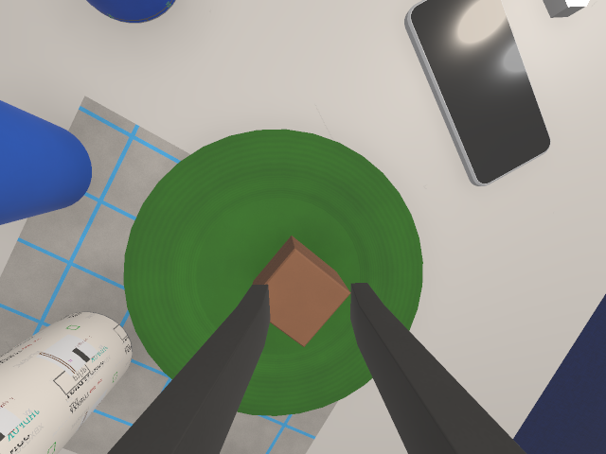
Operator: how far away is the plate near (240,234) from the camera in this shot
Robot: 215 mm.
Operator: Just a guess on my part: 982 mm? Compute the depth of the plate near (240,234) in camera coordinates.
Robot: 215 mm.
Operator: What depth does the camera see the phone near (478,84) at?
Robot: 211 mm.
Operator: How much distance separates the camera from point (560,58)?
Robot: 222 mm.
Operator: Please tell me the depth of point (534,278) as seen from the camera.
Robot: 249 mm.
